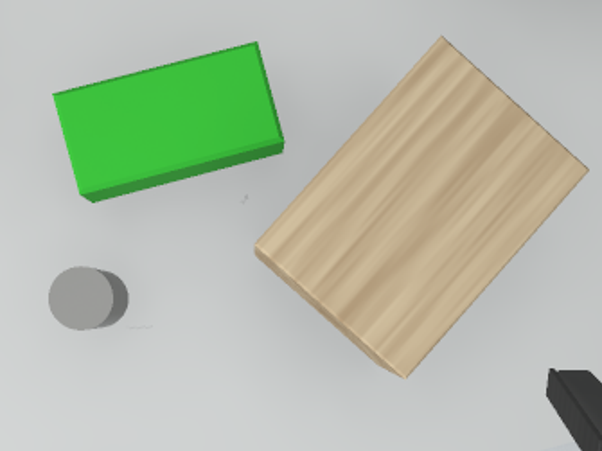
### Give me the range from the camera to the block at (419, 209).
Approximately 20 centimetres.

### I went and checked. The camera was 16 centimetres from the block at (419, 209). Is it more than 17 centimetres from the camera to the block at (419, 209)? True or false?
false

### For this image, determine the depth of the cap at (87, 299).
The depth is 17 centimetres.

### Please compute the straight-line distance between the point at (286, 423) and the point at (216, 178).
It comes to 6 centimetres.

